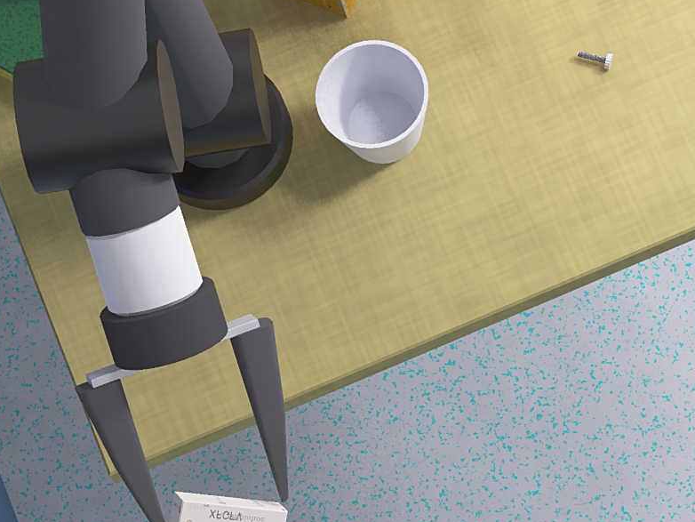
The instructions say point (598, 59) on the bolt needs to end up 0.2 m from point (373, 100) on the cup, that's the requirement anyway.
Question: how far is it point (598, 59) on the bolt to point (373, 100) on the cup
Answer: Approximately 0.17 m.

